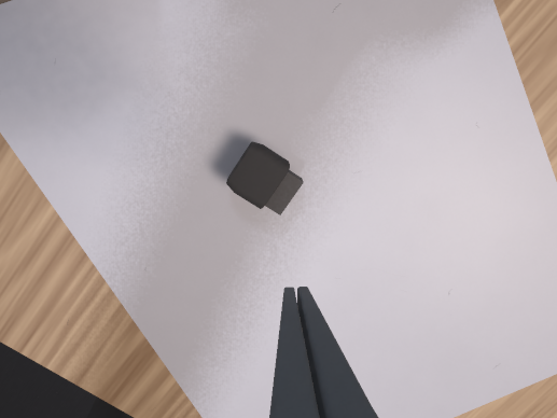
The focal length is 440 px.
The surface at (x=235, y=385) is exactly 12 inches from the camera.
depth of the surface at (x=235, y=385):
12 inches
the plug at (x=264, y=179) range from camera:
9.4 inches
